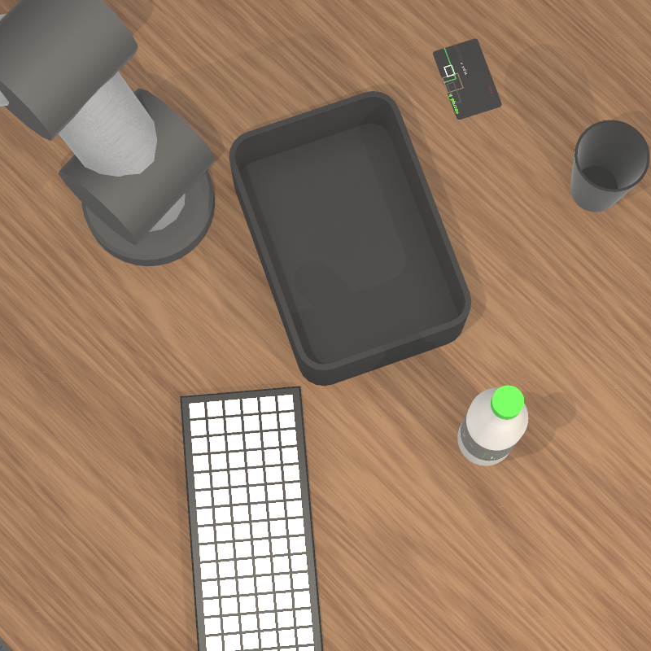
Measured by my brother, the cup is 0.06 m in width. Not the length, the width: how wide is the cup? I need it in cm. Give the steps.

Actual span = 6.0 cm (given)
There's nothing to calculate: the width is 6.0 cm.
